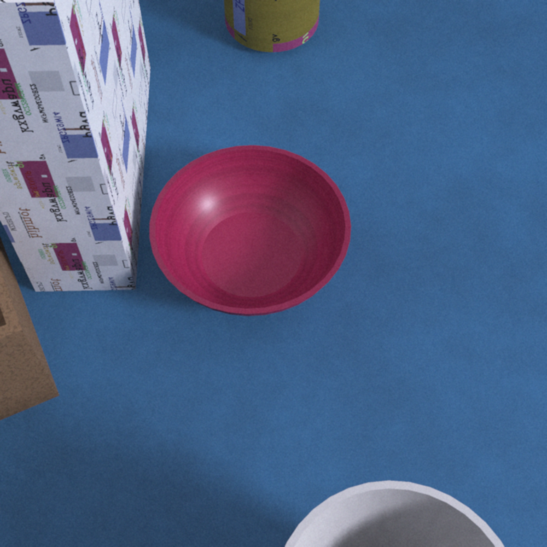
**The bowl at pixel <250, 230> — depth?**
roughly 48 cm

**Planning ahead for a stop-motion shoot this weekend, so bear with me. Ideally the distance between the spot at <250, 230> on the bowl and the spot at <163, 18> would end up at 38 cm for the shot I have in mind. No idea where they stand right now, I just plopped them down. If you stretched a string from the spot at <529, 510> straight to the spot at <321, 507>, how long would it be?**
roughly 14 cm

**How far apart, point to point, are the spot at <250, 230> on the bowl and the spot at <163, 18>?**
roughly 18.1 cm

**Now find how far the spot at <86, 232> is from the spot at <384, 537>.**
roughly 19.8 cm

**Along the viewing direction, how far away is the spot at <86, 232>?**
roughly 41.5 cm

